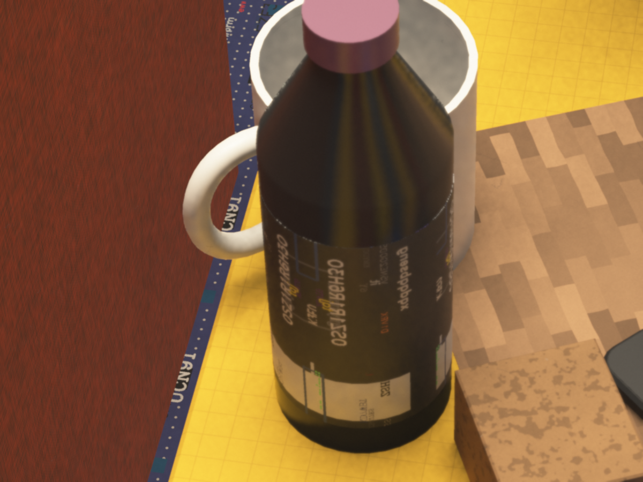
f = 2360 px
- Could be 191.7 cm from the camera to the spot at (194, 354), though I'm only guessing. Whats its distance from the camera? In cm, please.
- 206.1 cm
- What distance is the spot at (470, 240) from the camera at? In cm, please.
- 90.3 cm
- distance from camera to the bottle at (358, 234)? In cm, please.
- 75.4 cm
